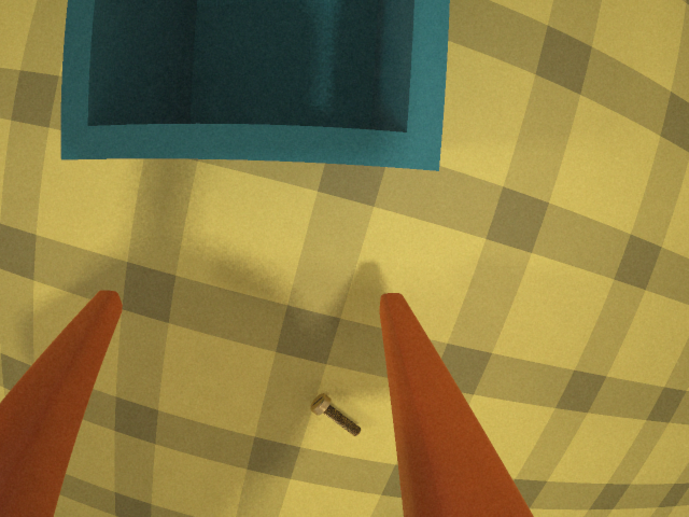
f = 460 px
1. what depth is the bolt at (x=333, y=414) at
Roughly 151 millimetres.
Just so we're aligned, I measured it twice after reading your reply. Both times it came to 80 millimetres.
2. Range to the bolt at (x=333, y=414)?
It's 80 millimetres, as stated.
